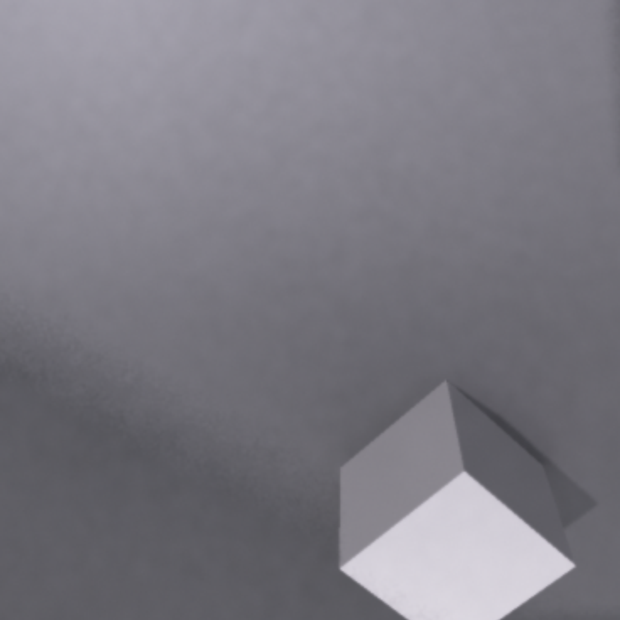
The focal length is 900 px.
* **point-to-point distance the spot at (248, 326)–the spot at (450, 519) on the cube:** 0.048 metres
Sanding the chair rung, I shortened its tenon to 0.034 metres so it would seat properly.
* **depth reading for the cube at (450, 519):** 0.142 metres
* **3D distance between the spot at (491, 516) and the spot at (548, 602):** 0.057 metres
